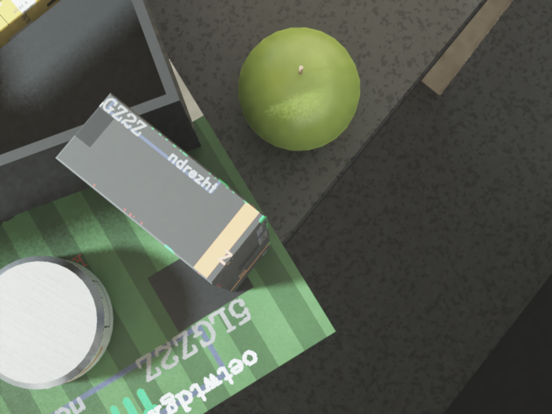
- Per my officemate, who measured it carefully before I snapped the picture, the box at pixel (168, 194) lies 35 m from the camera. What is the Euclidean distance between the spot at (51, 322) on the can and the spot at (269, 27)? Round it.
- 25 centimetres
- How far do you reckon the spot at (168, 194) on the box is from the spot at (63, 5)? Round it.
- 26 centimetres
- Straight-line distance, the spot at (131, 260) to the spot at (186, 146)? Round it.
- 9 centimetres
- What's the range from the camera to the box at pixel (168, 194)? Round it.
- 35 m can't be right. It looks like about 35 centimetres.
